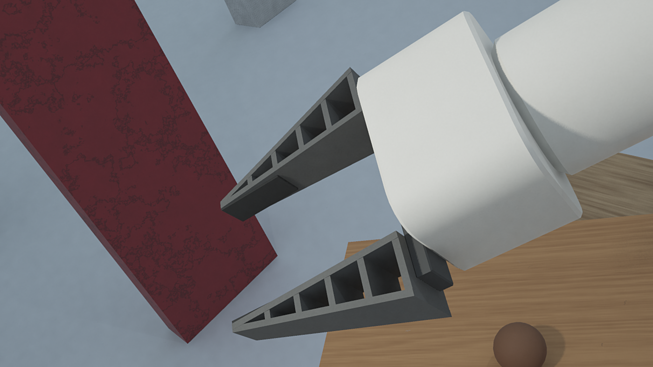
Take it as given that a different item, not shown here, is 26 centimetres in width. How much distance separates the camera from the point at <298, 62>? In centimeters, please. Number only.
309.9
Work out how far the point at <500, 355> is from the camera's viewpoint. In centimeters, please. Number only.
48.4
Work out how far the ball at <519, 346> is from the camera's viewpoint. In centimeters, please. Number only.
47.5
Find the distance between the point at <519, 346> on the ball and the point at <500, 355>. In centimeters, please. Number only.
1.7
